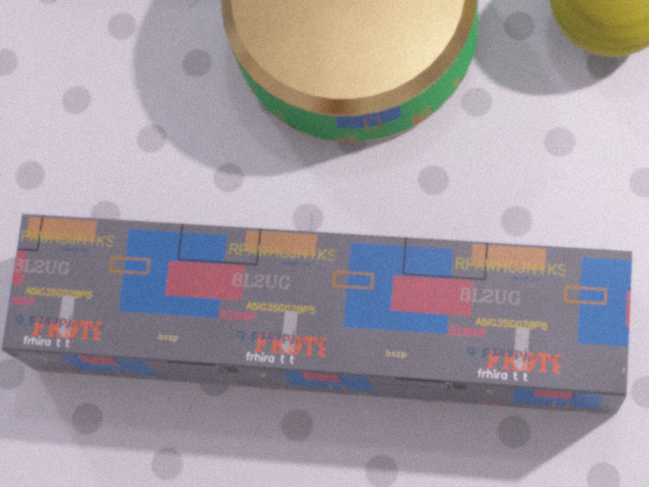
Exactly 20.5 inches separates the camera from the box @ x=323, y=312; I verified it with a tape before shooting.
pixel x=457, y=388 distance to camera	20.4 inches
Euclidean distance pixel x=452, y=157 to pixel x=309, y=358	4.4 inches
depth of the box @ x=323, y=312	20.5 inches
